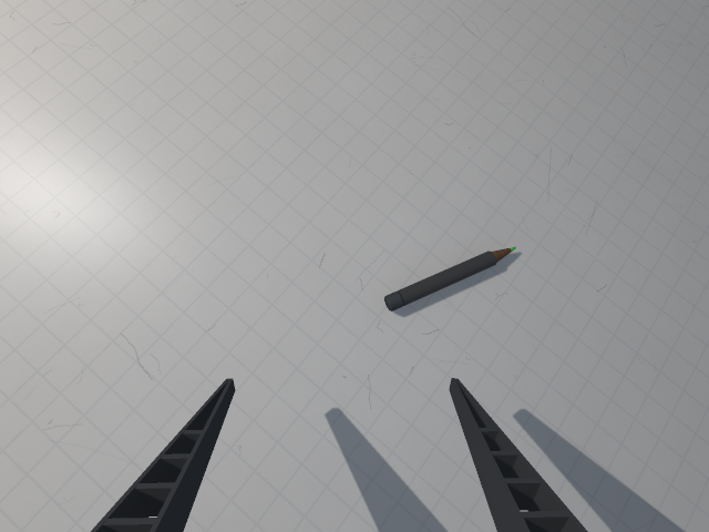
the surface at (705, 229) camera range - 22.1 centimetres.
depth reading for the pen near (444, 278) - 18.7 centimetres.
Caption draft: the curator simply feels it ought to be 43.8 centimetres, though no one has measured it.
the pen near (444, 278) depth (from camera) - 18.7 centimetres.
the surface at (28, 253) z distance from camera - 18.1 centimetres.
